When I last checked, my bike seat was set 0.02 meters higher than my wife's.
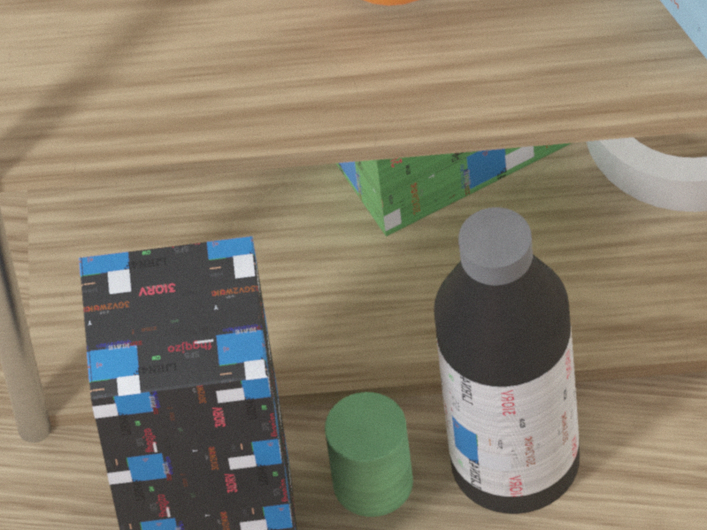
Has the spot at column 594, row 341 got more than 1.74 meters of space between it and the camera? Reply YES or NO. YES
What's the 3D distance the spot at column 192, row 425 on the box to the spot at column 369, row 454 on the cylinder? ~0.14 meters
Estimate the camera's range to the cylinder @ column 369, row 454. ~2.19 meters
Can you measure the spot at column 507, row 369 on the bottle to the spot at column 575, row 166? ~0.21 meters
